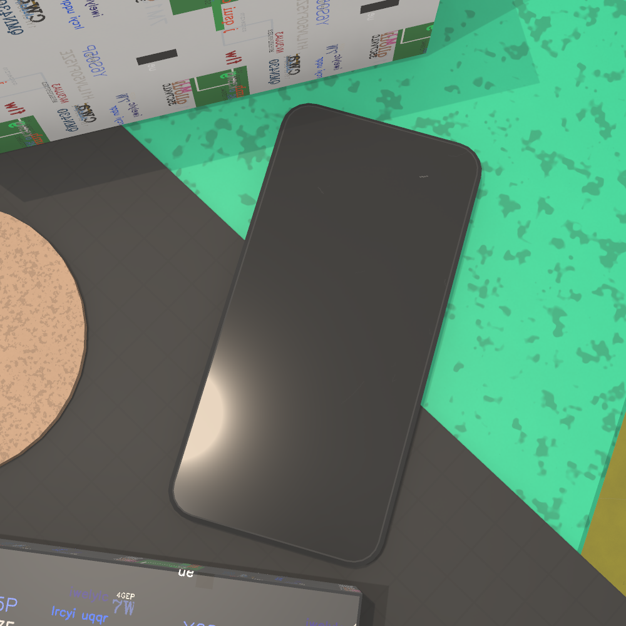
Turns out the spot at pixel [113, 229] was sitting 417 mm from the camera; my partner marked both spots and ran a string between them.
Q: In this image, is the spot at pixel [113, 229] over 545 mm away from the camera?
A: no
